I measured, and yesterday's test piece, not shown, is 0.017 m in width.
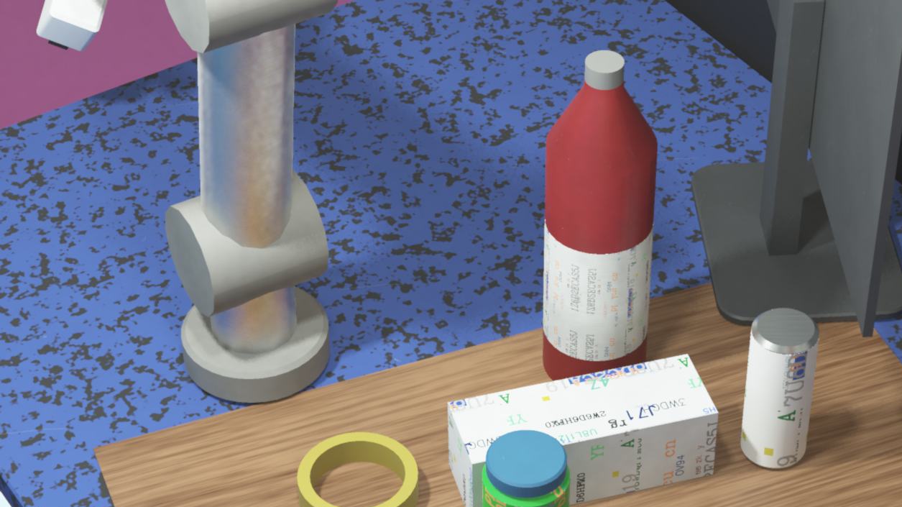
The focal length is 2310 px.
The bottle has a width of 0.1 m.
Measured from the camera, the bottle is 1.8 m away.
